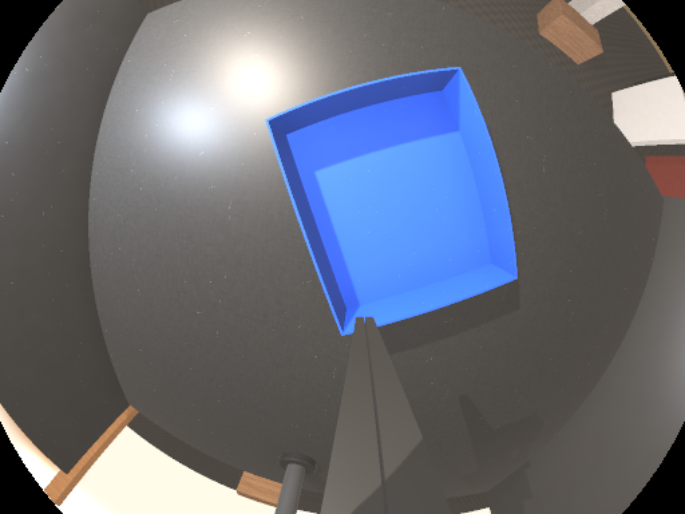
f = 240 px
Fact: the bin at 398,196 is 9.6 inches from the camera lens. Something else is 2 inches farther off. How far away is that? 11.6 inches
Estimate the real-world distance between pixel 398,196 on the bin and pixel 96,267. Approx. 24 inches
